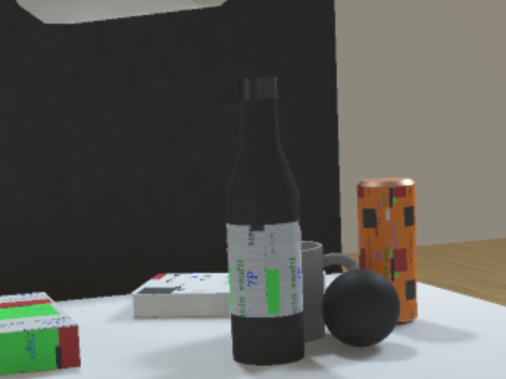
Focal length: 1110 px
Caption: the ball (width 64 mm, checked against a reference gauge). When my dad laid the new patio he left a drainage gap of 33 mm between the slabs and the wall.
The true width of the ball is 64 mm.
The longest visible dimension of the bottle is 230 mm.
